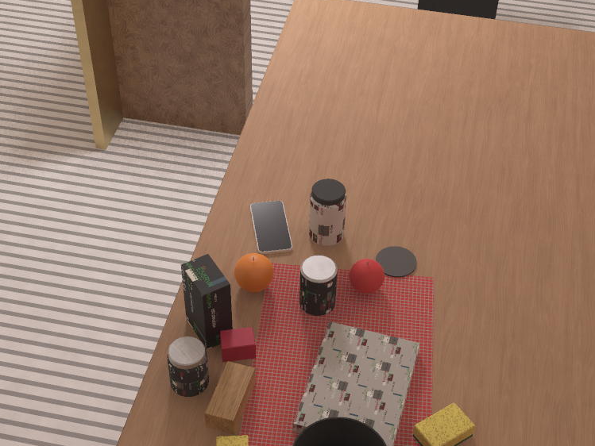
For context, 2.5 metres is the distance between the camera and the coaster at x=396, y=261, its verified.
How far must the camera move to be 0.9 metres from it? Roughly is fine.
That comes to 1.6 metres.

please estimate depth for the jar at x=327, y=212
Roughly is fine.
The depth is 2.4 metres.

